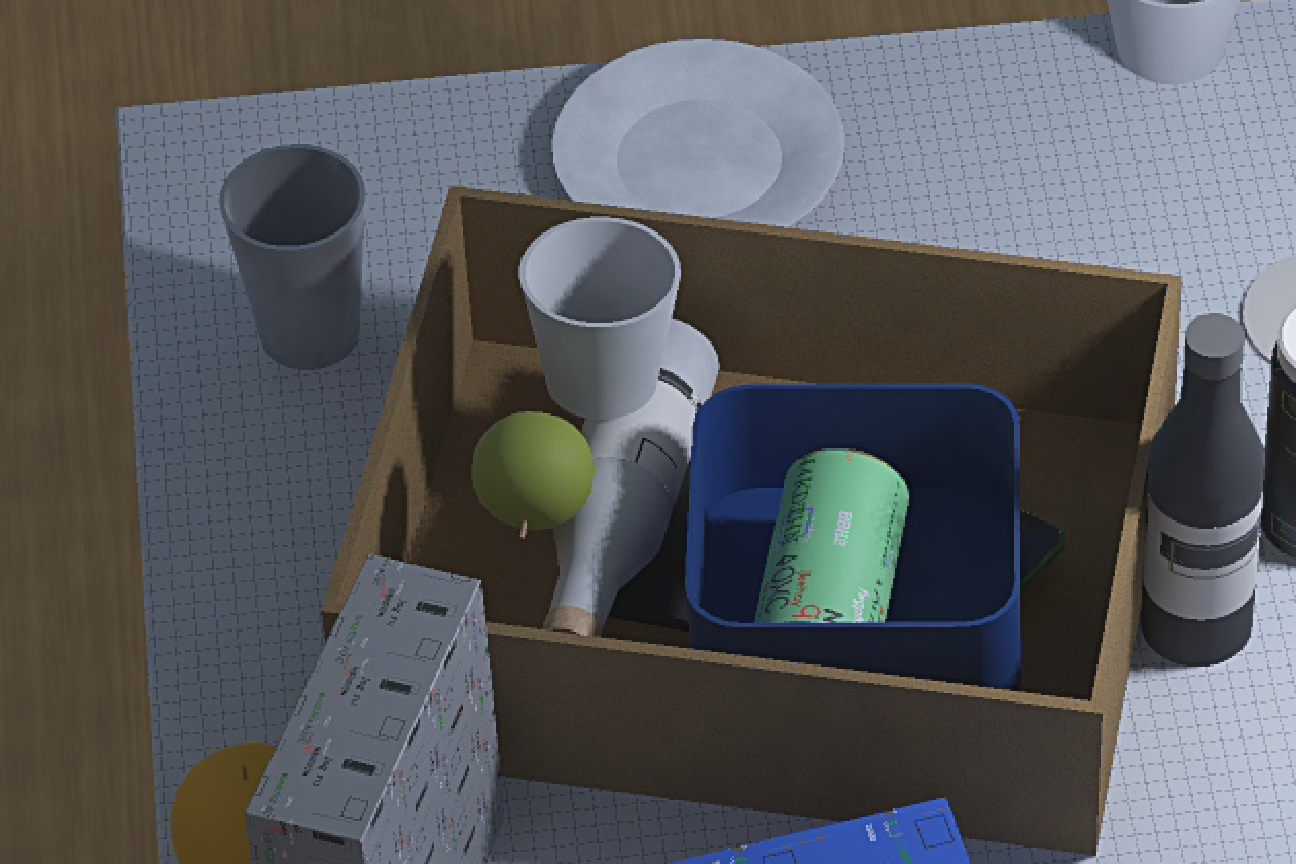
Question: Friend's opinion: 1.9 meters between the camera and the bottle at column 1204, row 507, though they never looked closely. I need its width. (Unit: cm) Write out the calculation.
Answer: Depth ≈ 278.7 cm
Edges: (1149, 486), (1262, 493)
Size in pixels = √((1262 − 1149)² + (493 − 486)²) = 113 px
Focal length ≈ 5420 px
True size = depth × size in pixels ÷ focal length = 278.7 × 113 ÷ 5420 = 5.8 cm
